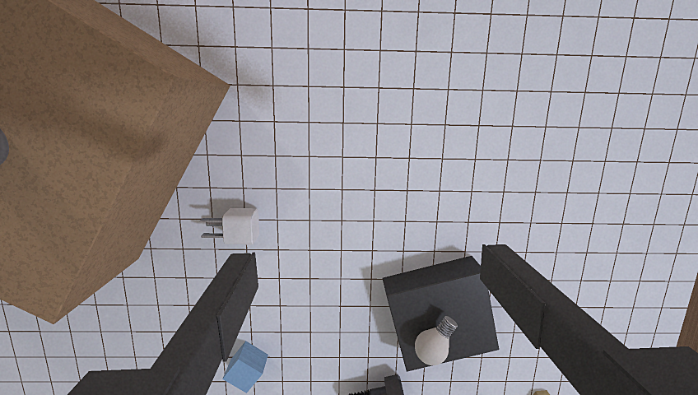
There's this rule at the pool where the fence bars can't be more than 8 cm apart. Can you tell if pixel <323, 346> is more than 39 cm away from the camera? No.
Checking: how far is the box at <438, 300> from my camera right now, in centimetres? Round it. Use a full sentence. The box at <438, 300> has a depth from the camera of 29 cm.
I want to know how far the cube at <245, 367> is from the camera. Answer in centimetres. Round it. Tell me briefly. The cube at <245, 367> sits 31 cm from the camera.
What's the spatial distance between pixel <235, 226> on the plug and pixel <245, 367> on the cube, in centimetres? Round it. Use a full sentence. Measured in 3D, the distance from pixel <235, 226> on the plug to pixel <245, 367> on the cube is 13 cm.
